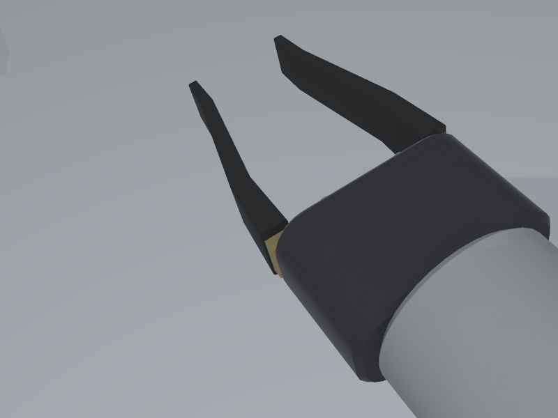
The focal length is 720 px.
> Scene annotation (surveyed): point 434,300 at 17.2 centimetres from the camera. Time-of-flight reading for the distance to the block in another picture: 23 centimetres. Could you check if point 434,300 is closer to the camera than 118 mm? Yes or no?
No.
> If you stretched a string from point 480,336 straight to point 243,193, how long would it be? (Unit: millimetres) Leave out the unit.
91
